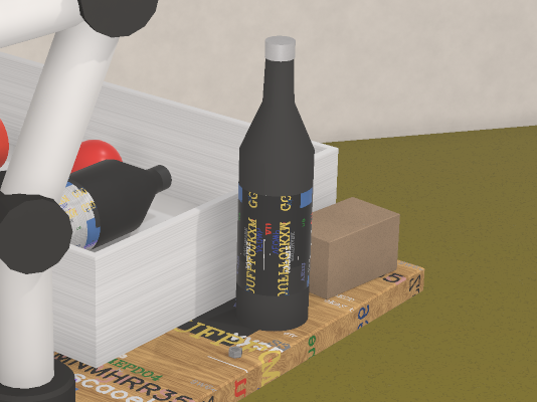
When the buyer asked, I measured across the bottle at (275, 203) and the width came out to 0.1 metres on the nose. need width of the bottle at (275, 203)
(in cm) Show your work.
Real size = 10.0 cm (from the question)
No estimate is needed, so the answer is 10.0 cm.
